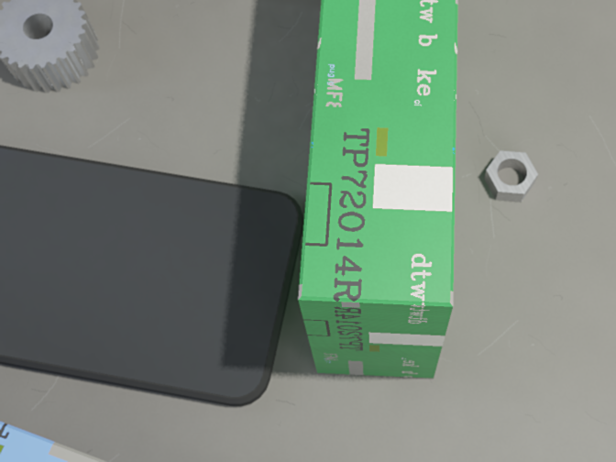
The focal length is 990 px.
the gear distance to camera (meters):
0.364
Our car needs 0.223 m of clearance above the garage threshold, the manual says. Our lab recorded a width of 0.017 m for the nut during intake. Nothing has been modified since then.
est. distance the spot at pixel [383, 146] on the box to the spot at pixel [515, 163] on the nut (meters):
0.107
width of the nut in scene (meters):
0.017
